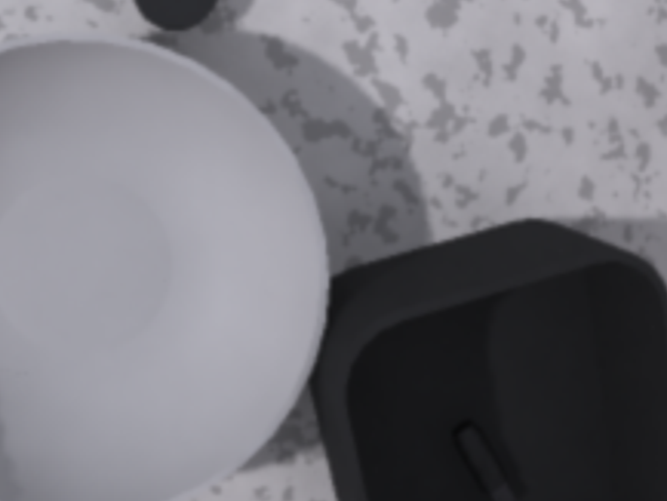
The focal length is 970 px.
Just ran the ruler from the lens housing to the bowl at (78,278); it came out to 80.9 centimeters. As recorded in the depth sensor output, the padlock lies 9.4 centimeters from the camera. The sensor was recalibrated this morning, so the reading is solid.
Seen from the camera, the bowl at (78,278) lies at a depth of 80.9 centimeters.
